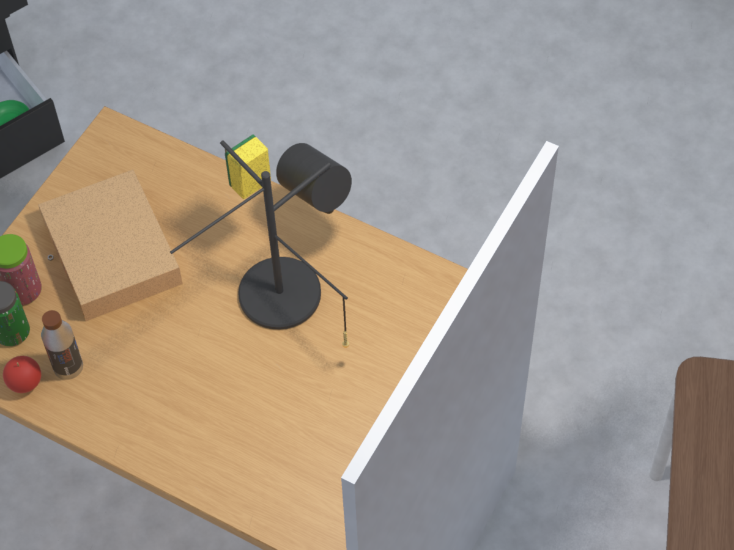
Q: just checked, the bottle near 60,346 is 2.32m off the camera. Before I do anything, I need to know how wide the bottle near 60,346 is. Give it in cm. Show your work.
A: Depth ≈ 232.0 cm (as stated)
Endpoints: (46, 349), (75, 339)
Size in the image = √((75 − 46)² + (349 − 339)²) = 31 px
Focal length ≈ 1660 px
Actual size = depth × size in the image ÷ focal length = 232.0 × 31 ÷ 1660 = 4.3 cm
